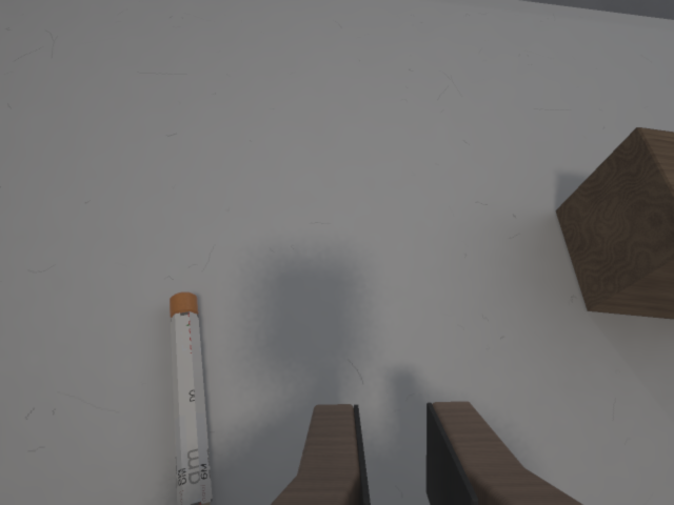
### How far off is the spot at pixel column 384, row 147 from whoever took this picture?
21.9 centimeters

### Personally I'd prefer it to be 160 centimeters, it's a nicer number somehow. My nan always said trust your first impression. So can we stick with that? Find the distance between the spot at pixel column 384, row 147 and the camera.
21.9 centimeters

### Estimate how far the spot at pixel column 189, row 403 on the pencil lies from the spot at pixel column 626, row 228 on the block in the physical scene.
18 centimeters

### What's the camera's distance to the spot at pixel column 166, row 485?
12.5 centimeters

